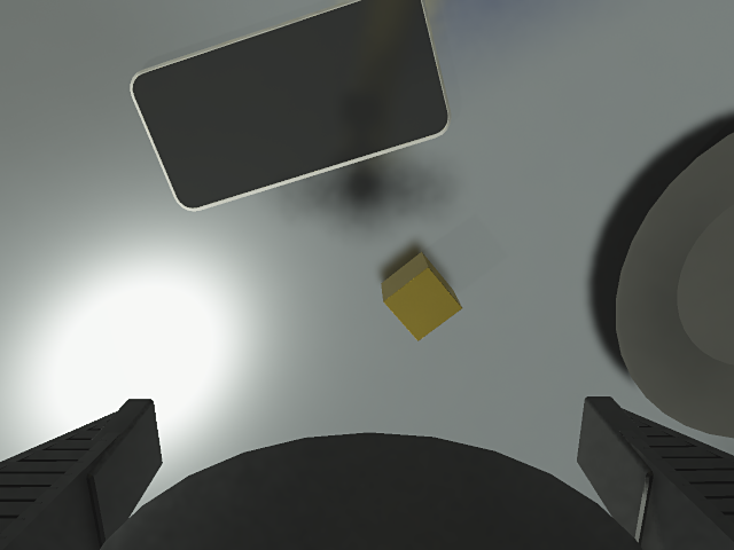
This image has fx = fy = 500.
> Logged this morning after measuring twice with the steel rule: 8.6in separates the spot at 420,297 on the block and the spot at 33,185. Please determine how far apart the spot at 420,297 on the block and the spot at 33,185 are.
8.6in.
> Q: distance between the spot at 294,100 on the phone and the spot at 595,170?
6.5in.
